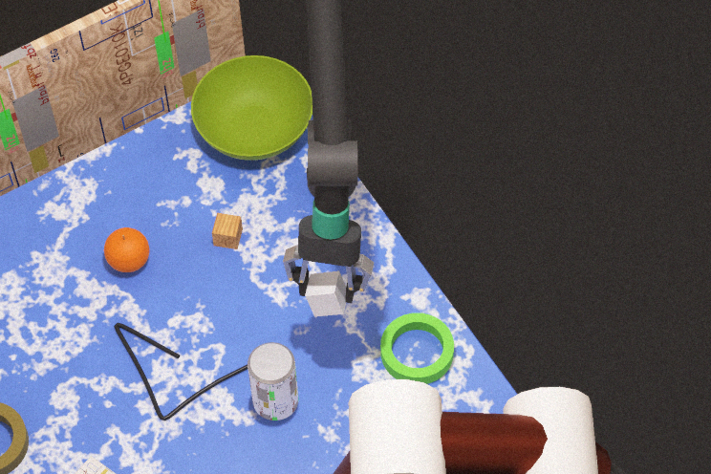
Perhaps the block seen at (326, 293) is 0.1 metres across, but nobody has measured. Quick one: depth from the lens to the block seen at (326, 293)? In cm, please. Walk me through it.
True size ~ 5.4 cm
Edges: (306, 293), (345, 293)
Size in pixels = 345 - 306 = 39 px
Focal length ~ 1890 px
Depth = focal length * true size / size in pixels = 1890 * 5.4 / 39 = 261.7 cm
